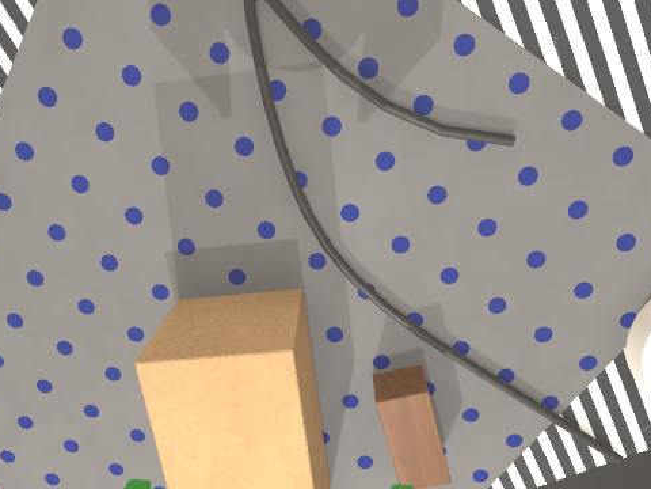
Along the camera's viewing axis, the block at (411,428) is 31.5cm out.
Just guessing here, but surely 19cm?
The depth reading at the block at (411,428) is 31.5cm.
